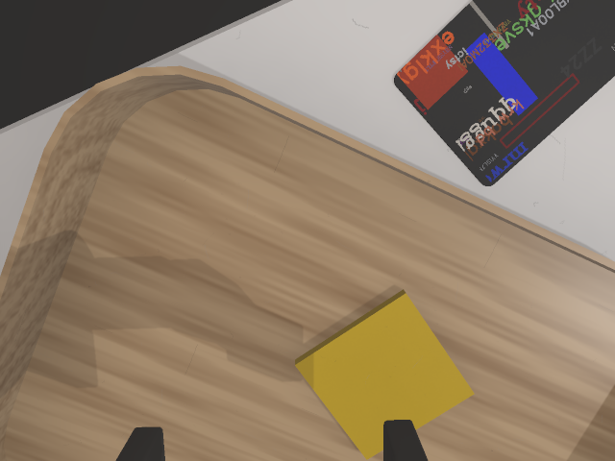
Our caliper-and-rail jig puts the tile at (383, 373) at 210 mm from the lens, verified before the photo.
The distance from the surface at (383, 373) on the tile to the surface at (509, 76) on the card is 138 mm.
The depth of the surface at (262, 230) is 201 mm.
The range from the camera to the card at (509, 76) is 193 mm.
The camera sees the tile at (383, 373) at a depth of 210 mm.
